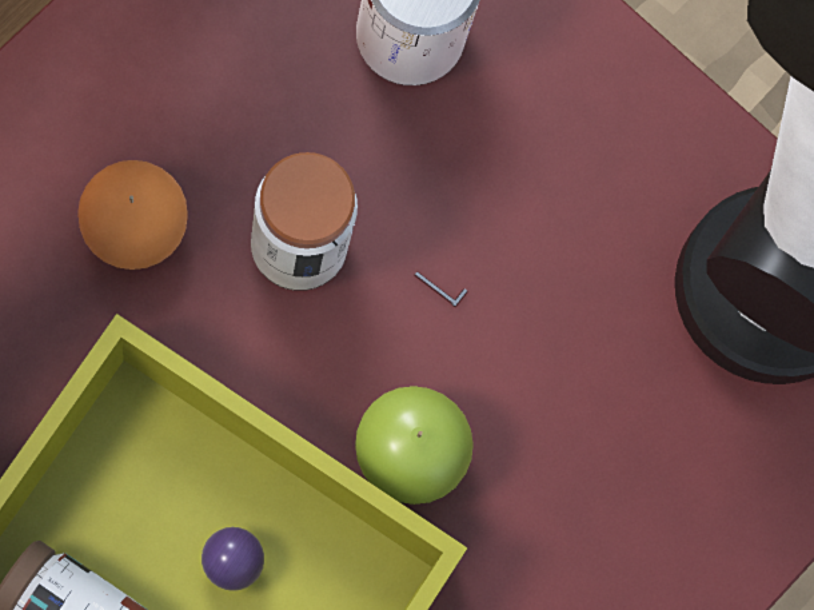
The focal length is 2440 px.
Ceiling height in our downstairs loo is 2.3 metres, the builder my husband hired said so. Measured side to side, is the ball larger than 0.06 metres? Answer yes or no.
no
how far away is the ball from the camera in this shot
1.52 metres
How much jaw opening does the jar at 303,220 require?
0.06 metres
